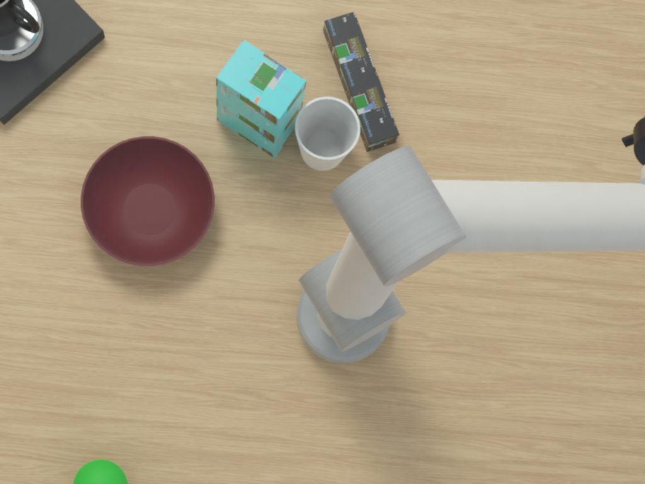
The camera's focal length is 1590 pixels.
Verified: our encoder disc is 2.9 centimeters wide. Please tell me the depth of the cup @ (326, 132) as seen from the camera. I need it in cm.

Approximately 207 centimeters

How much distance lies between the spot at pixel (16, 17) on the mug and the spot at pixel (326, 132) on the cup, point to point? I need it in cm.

Approximately 42 centimeters

